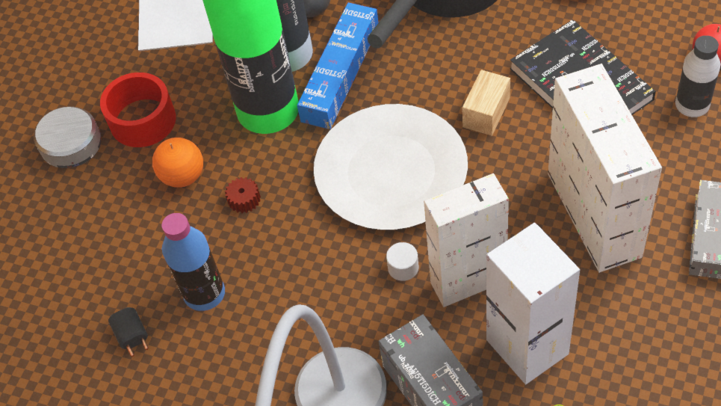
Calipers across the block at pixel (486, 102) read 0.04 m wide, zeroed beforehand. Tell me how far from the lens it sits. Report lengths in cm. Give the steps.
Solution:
Physical span ≈ 4.0 cm (your figure)
Opposite edges: (468, 94), (503, 110)
Apparent span = √((503 - 468)² + (110 - 94)²) = 38 px
Focal length ≈ 1160 px
Depth = focal length · physical span / apparent span = 1160 · 4.0 / 38 = 122.1 cm
